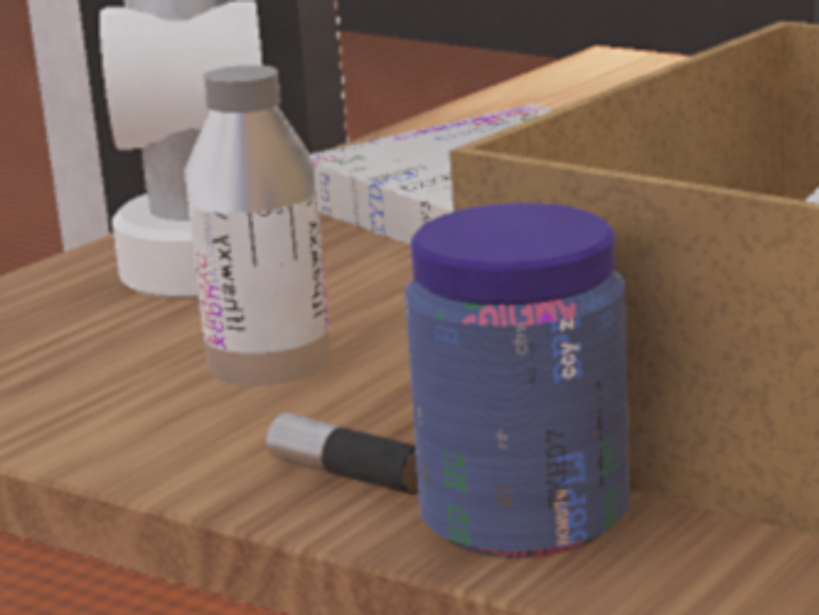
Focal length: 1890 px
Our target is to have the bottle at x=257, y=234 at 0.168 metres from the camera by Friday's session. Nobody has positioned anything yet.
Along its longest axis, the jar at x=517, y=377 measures 0.122 metres.
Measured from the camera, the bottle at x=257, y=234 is 0.778 metres away.
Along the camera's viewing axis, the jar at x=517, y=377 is 0.621 metres out.
